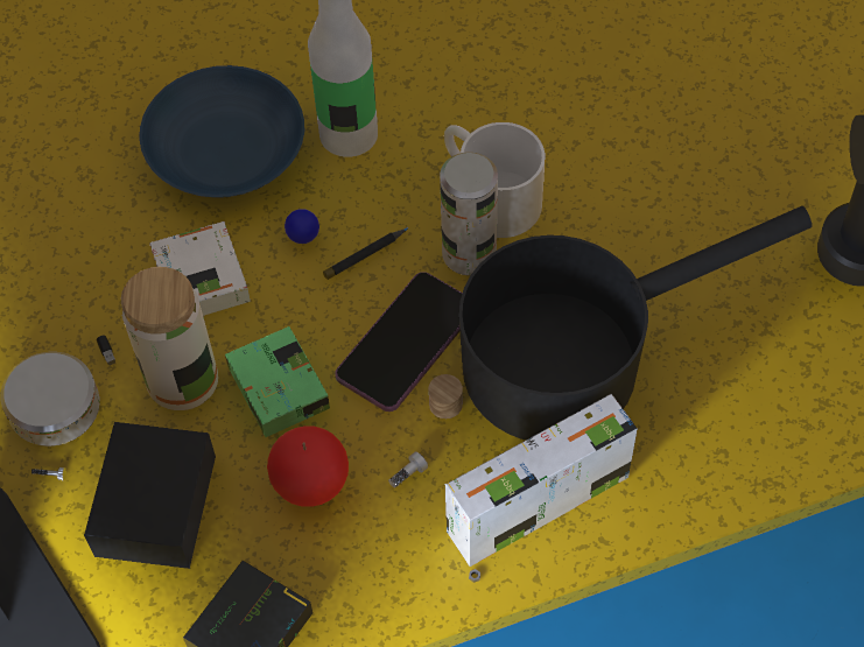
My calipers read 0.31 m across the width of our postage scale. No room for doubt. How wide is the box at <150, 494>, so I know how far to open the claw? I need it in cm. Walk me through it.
Depth ≈ 148.2 cm
Edge pixels: (98, 482), (203, 506)
Size in pixels = √((203 − 98)² + (506 − 482)²) = 108 px
Focal length ≈ 1690 px
Actual size = depth × size in pixels / focal length = 148.2 × 108 / 1690 = 9.5 cm
